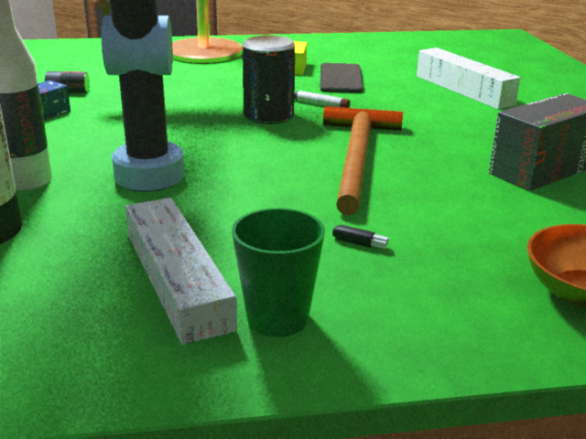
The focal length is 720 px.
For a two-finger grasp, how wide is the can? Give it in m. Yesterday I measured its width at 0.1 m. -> 0.1
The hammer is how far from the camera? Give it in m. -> 1.237
